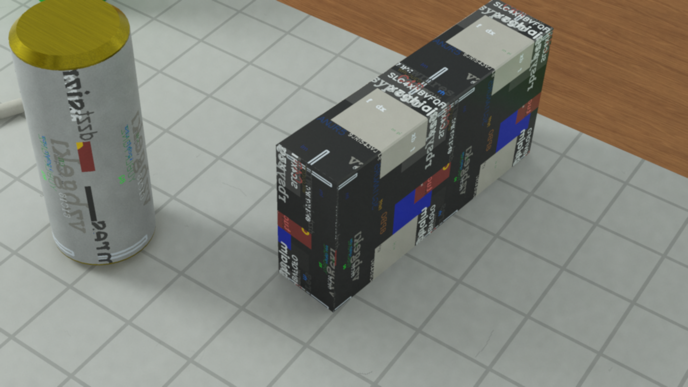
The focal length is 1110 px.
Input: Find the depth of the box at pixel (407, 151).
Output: 52.2 centimetres
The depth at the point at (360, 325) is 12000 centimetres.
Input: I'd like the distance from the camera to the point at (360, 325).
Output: About 54.5 centimetres, going by the photo. Is 12000 centimetres a typo?
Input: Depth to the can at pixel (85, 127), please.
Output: 49.9 centimetres
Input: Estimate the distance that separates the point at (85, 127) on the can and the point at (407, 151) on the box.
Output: 14.8 centimetres
